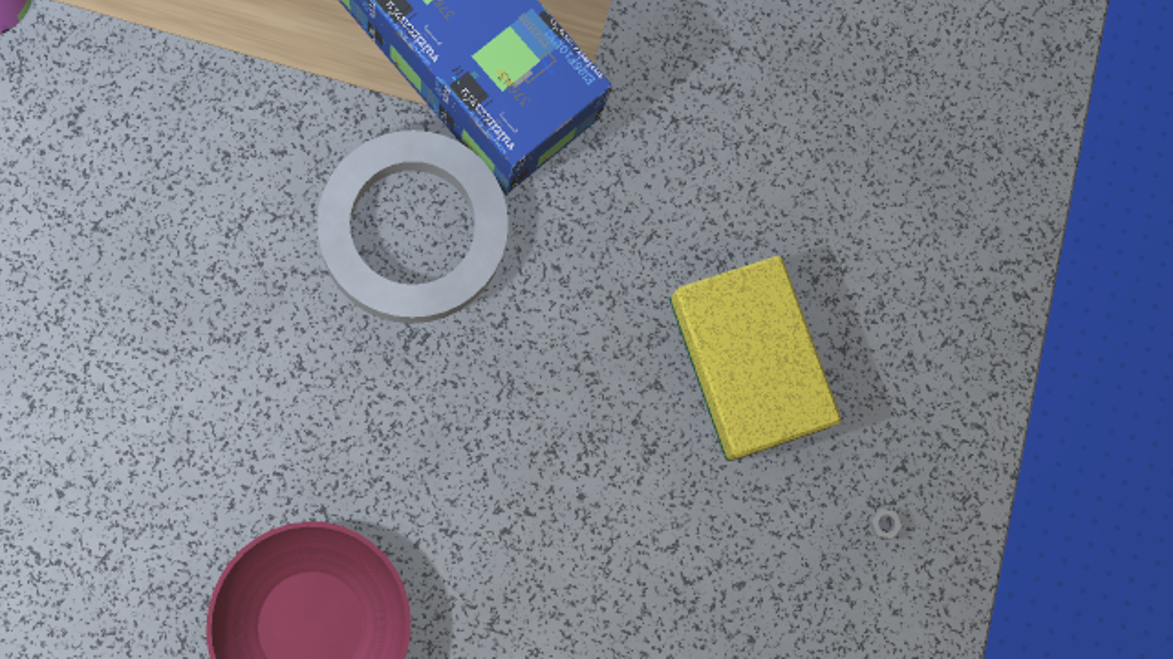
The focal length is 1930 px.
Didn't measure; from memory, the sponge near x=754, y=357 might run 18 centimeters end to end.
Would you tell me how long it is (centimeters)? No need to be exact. close to 11 centimeters
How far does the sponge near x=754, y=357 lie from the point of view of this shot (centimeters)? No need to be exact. About 115 centimeters from the camera.
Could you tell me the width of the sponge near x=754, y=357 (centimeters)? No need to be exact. Looks like 7 centimeters.
